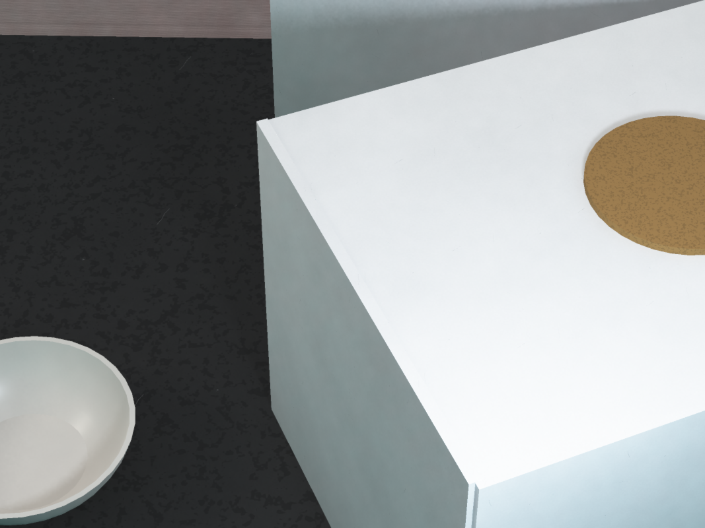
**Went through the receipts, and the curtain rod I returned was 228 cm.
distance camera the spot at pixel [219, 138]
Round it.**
112 cm

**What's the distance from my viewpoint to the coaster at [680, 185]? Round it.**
77 cm

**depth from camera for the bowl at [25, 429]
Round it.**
94 cm

